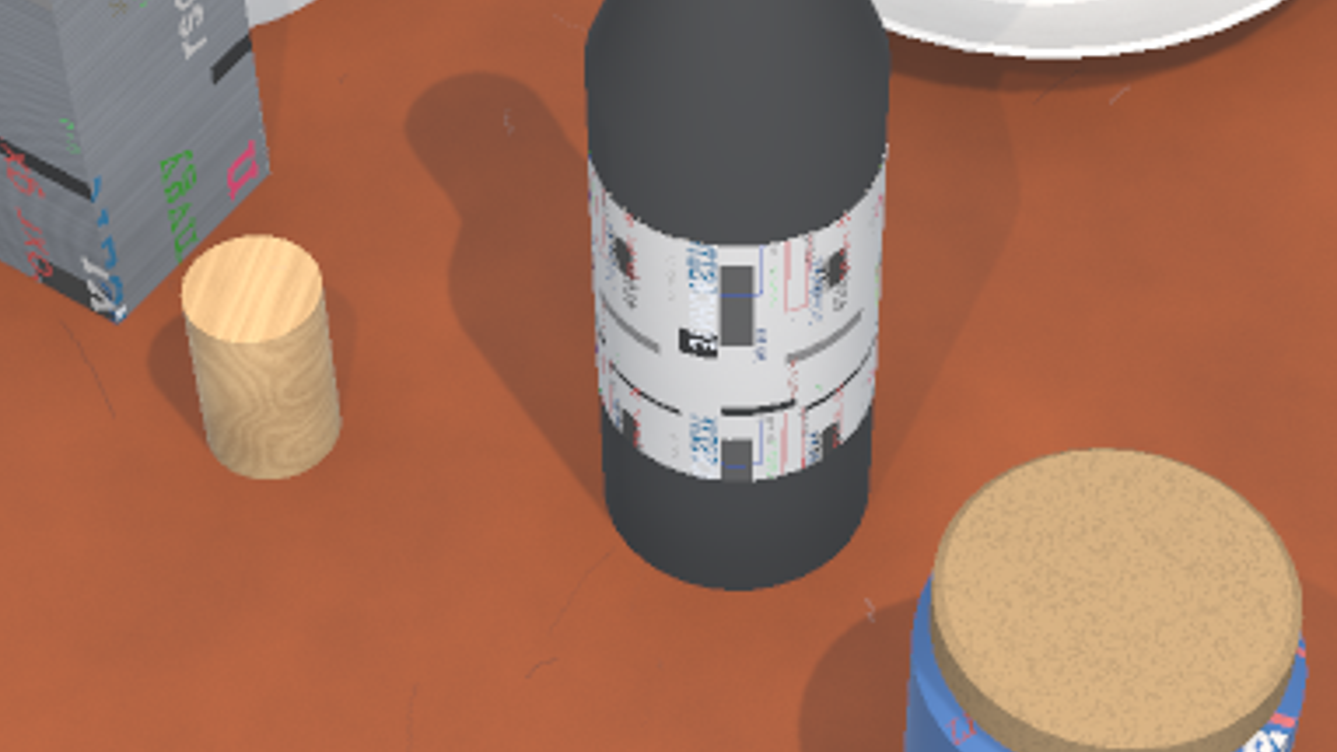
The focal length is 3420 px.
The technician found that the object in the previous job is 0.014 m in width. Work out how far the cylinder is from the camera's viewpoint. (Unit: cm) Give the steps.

True size ~ 3.0 cm
Opposite edges: (193, 369), (328, 346)
Apparent size = sqrt((328 - 193)**2 + (369 - 346)**2) = 137 px
Depth = focal length * true size / apparent size = 3420 * 3.0 / 137 = 74.9 cm
